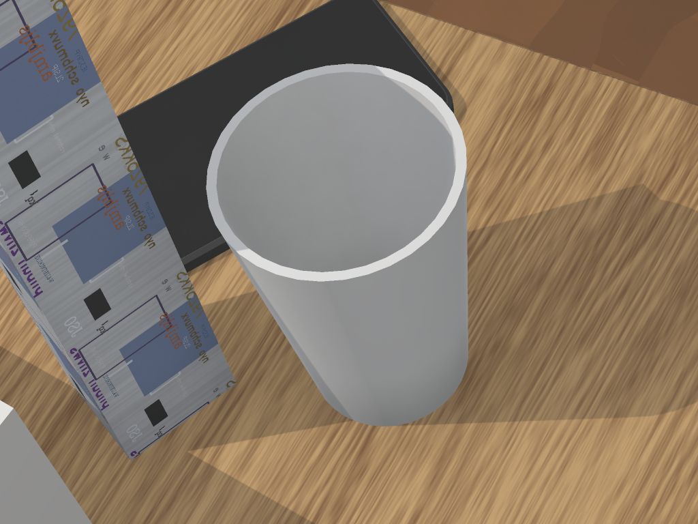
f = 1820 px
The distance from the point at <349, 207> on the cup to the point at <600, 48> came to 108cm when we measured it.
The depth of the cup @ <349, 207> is 65cm.
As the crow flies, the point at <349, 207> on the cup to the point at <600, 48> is 108cm.
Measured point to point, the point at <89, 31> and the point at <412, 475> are 26cm apart.
